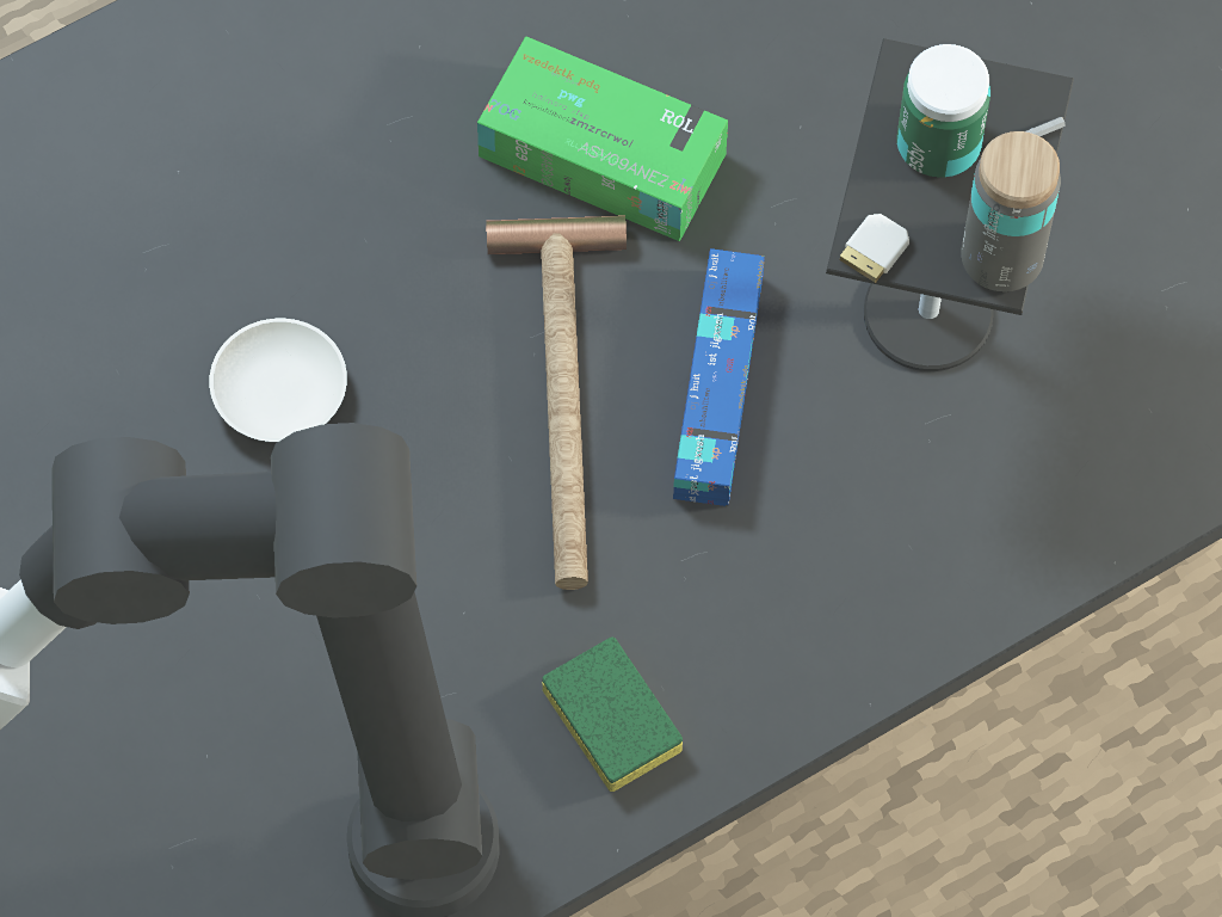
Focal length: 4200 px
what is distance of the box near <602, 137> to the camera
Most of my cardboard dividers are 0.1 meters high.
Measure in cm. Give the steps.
Real size ≈ 18.6 cm
Endpoints: (494, 92), (709, 183)
Apparent size = sqrt((709 - 494)^2 + (183 - 92)^2) = 233 px
Distance = focal length * real size / apparent size = 4200 * 18.6 / 233 = 335.3 cm
